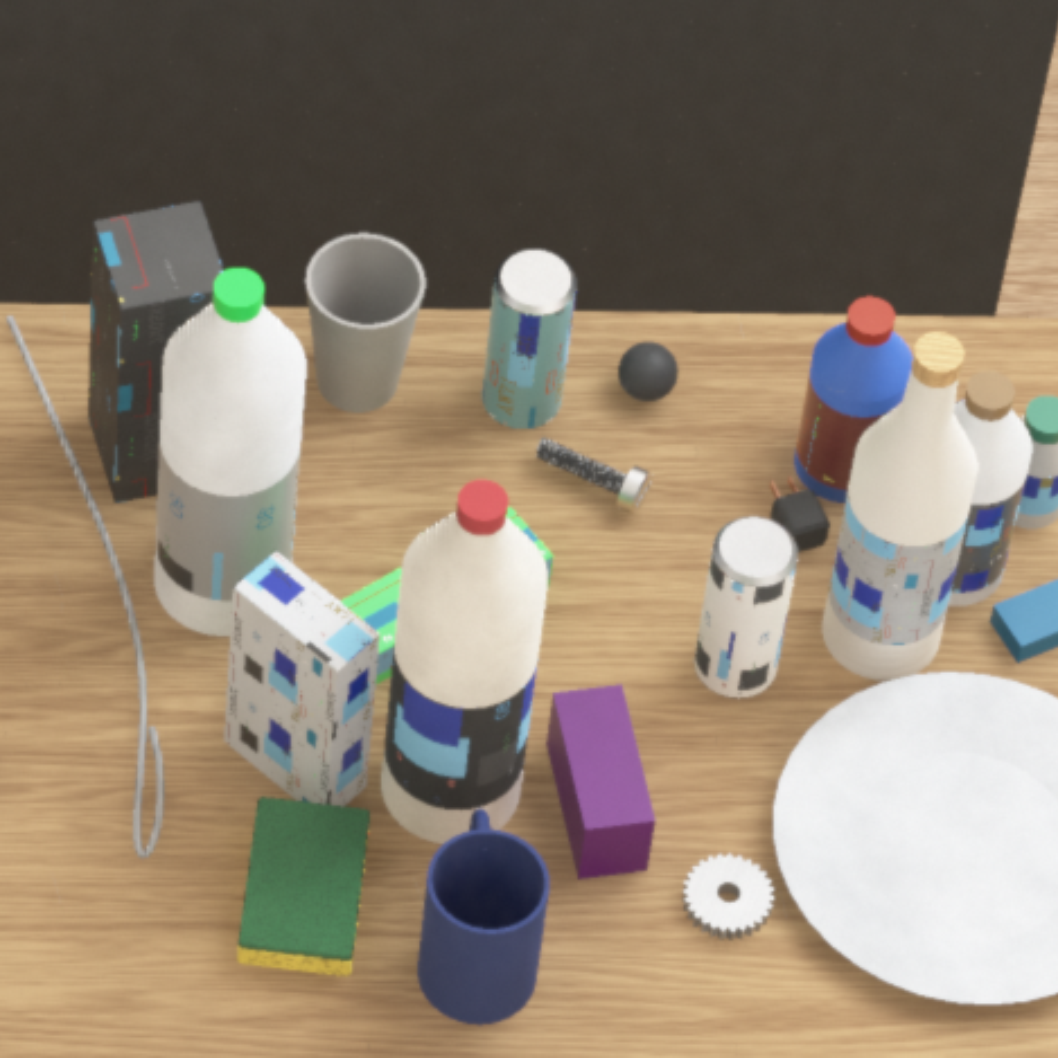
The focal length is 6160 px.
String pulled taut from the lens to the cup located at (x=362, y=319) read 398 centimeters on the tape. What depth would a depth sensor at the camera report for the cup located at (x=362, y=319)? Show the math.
Distance: about 398.0 cm (from the question)
No estimate is needed, so the answer is 398.0 cm.
